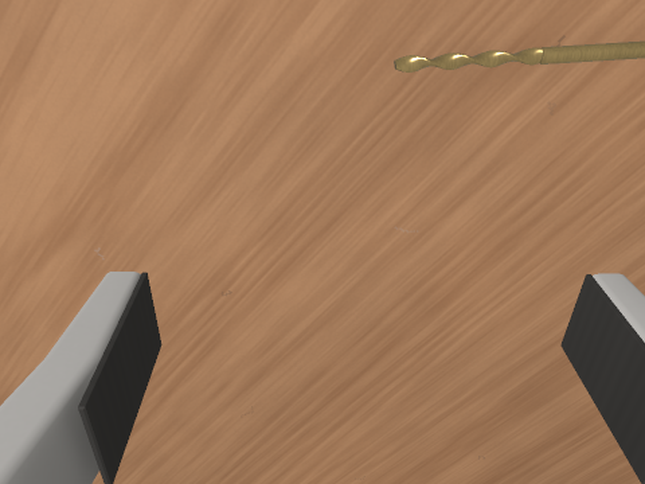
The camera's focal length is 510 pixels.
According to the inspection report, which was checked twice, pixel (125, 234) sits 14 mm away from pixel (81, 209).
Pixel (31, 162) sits 140 mm from the camera.
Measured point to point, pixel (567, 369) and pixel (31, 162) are 188 mm apart.
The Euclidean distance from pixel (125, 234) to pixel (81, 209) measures 14 mm.
